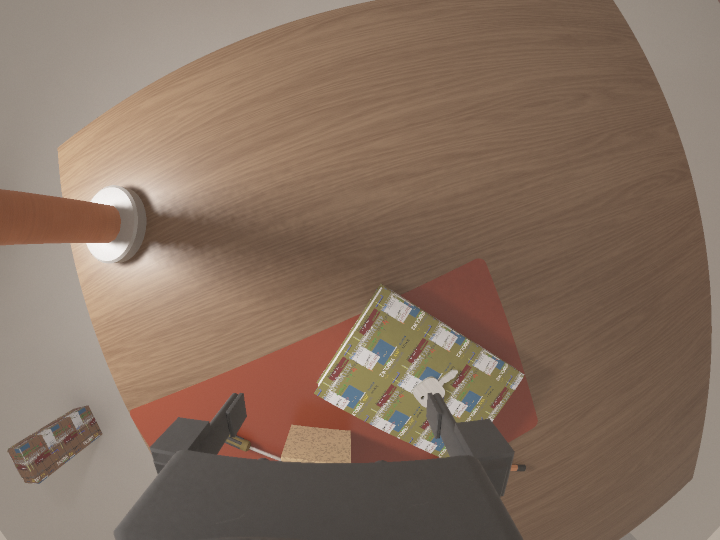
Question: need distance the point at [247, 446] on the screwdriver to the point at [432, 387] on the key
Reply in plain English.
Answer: They're about 21.5 cm apart.

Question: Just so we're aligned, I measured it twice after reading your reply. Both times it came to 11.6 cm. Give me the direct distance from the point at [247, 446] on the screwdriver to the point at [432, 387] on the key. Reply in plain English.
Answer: 11.6 cm

